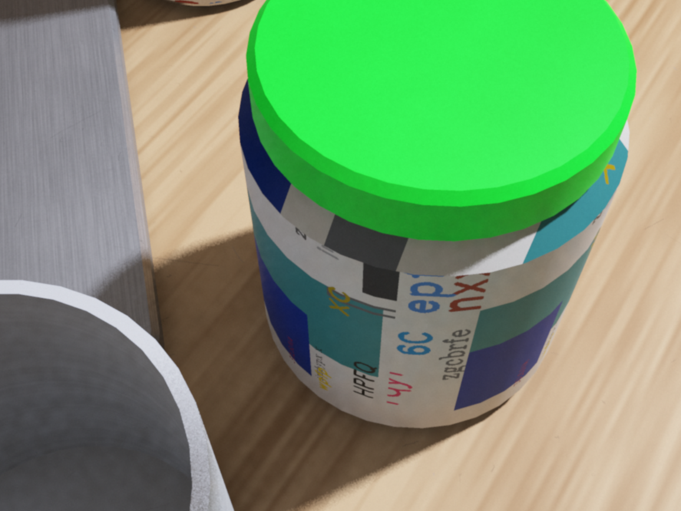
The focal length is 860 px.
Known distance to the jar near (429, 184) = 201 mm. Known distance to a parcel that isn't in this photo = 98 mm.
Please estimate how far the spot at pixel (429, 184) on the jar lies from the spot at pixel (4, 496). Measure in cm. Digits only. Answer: 19
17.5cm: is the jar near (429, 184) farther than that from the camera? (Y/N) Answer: Y
